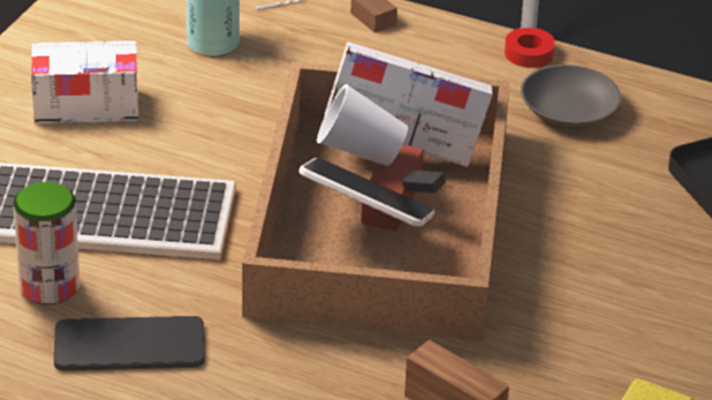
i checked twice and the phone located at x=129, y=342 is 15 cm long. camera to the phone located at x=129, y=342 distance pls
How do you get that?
Physical span ≈ 15.0 cm, as given
Endpoints: (54, 345), (202, 341)
Span in the image = √((202 - 54)² + (345 - 341)²) = 148 px
Focal length ≈ 2290 px
Depth = focal length · physical span / span in the image = 2290 · 15.0 / 148 = 232.1 cm
